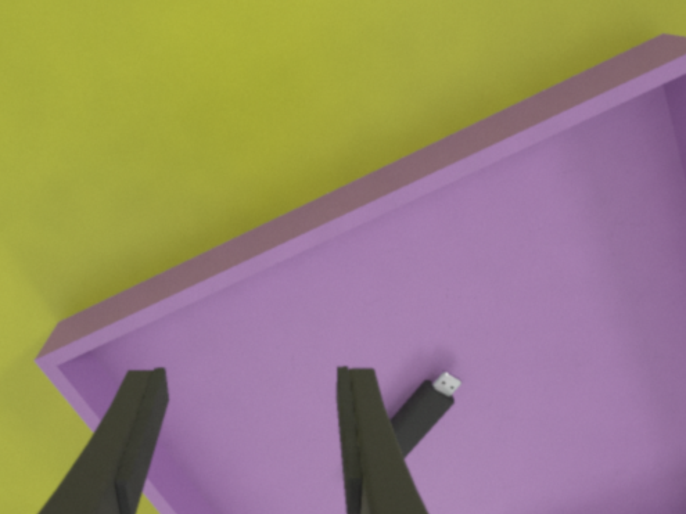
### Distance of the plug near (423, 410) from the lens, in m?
0.207 metres

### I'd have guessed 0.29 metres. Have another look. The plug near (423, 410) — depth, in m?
0.207 metres

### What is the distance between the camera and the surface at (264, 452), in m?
0.218 metres

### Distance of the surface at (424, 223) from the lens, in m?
0.186 metres

